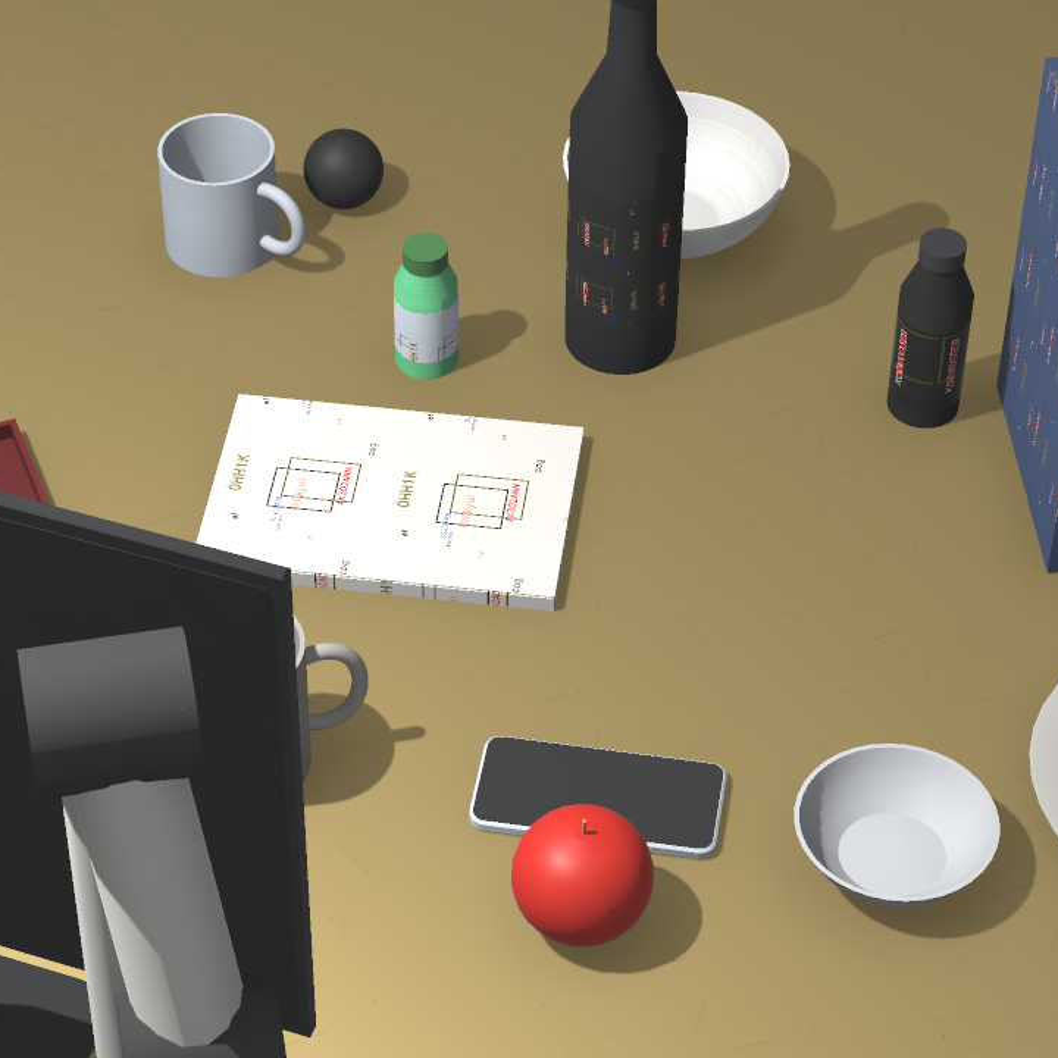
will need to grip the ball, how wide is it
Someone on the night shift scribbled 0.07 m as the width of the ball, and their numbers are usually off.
0.05 m
